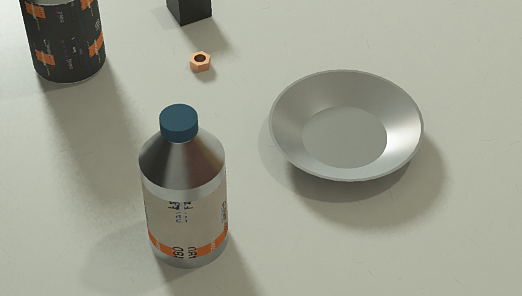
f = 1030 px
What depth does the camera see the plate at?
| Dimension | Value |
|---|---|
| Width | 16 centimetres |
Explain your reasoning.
Actual size ≈ 16.0 cm (your figure)
Endpoints: (268, 119), (423, 131)
Size in the image = sqrt((423 - 268)^2 + (131 - 119)^2) = 155 px
Distance from the camera = focal length * actual size / size in the image = 1030 * 16.0 / 155 = 106.3 cm
